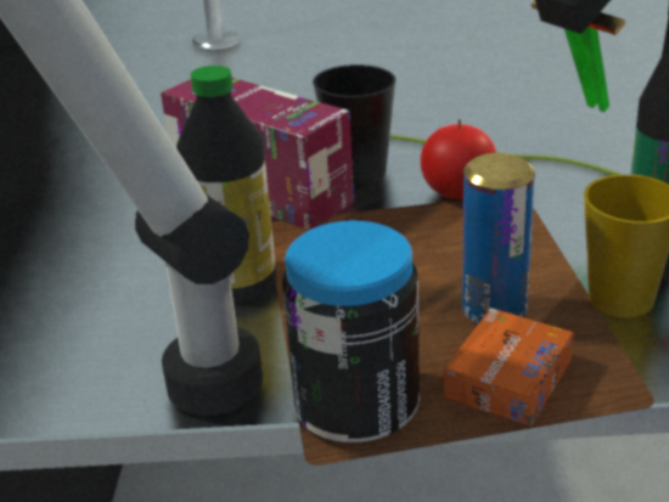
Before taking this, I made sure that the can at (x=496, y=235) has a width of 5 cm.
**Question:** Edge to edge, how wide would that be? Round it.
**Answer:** 5 cm

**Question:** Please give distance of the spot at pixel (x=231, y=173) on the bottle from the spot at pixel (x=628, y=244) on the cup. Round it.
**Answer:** About 30 cm

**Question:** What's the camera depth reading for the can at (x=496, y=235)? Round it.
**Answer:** About 72 cm

